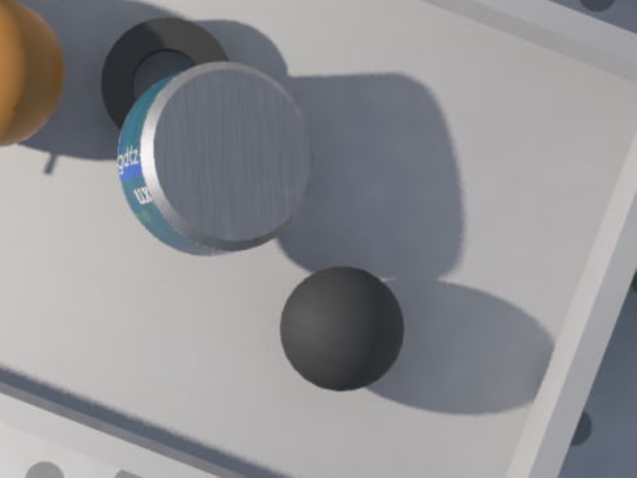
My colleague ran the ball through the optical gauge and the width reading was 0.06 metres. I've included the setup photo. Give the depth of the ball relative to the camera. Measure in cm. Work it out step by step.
Real span = 6.0 cm (your figure)
Edge pixels: (280, 328), (403, 328)
Apparent span = 403 - 280 = 123 px
Focal length ≈ 2890 px
Depth = focal length · real span / apparent span = 2890 · 6.0 / 123 = 141.0 cm
